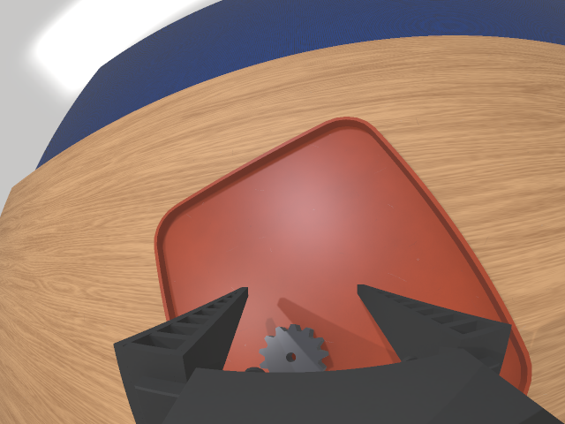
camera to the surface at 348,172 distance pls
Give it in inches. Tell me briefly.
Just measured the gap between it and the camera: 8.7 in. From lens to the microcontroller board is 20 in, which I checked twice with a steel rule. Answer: From what you told me, 8.7 in.
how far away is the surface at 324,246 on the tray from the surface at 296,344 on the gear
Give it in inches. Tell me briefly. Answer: It comes to 3 in.
